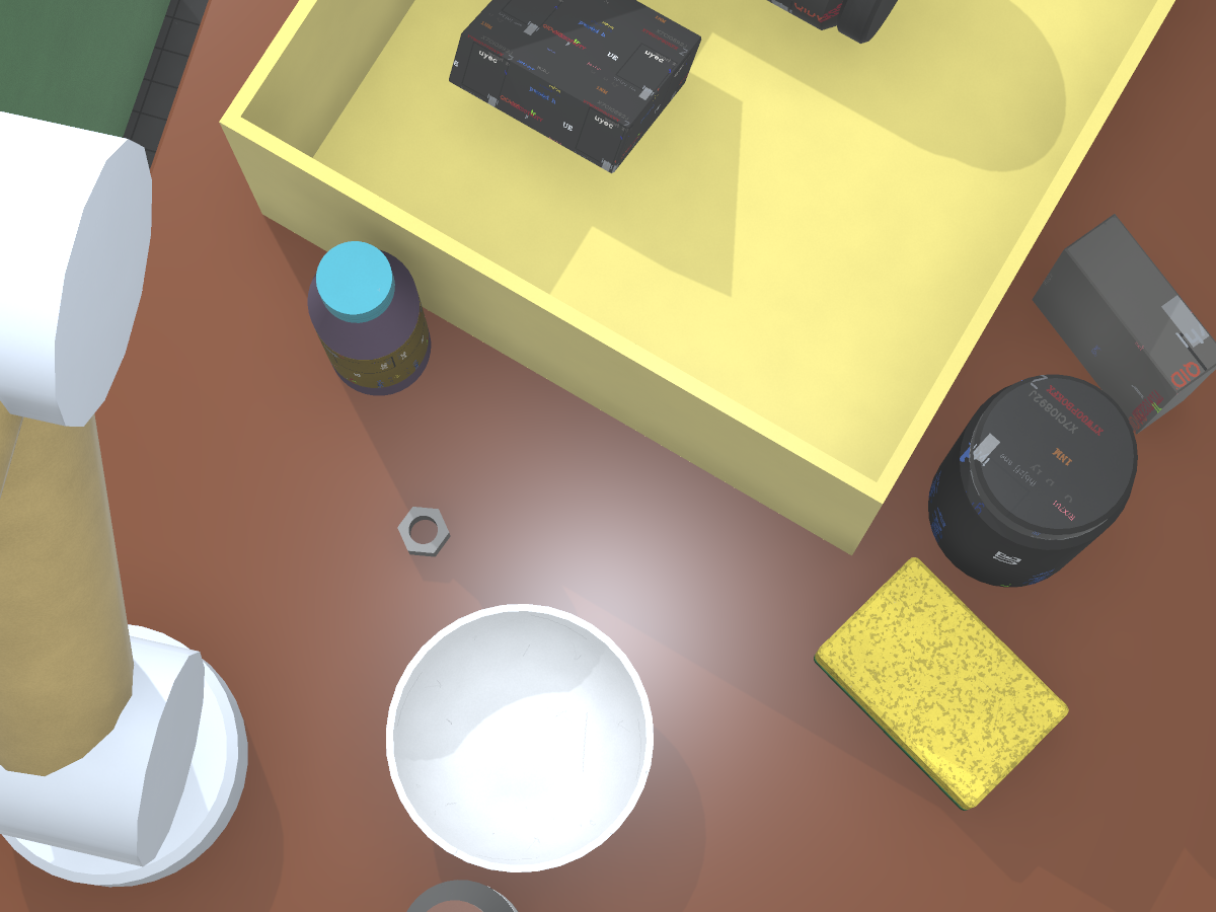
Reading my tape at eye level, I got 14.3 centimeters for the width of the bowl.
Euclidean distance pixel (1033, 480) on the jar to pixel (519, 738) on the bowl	32.3 centimeters
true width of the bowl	14.3 centimeters
